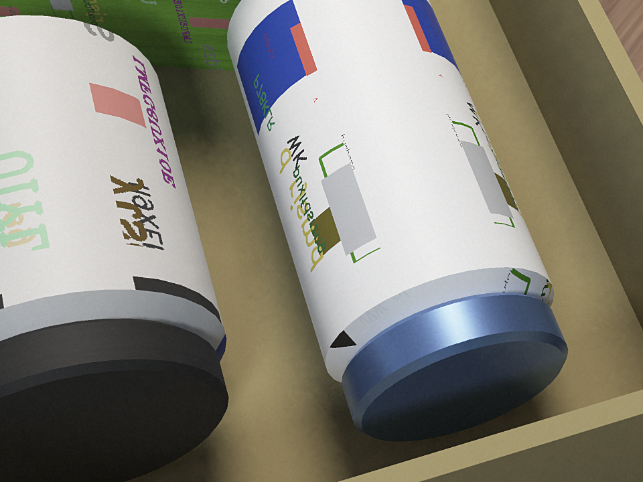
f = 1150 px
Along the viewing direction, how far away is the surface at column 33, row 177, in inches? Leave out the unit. 11.9
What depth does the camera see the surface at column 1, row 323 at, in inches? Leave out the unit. 11.2
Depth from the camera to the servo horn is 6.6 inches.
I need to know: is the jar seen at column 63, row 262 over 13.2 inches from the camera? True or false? false
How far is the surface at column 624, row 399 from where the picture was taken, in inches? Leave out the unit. 10.9
